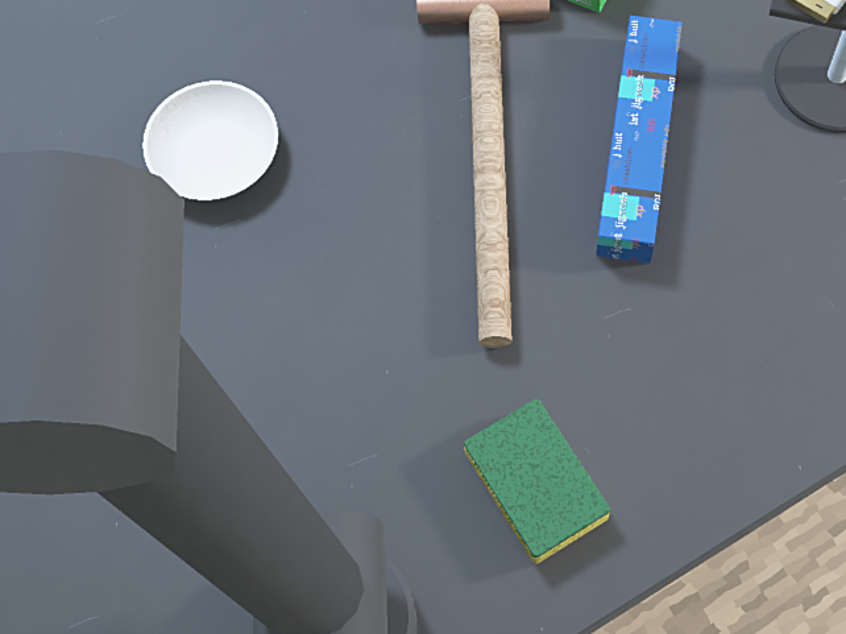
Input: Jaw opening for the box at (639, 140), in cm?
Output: 4.2 centimeters.
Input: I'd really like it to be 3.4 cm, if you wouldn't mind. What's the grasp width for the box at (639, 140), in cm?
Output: 4.2 centimeters.
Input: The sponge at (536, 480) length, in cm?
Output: 10.2 centimeters.
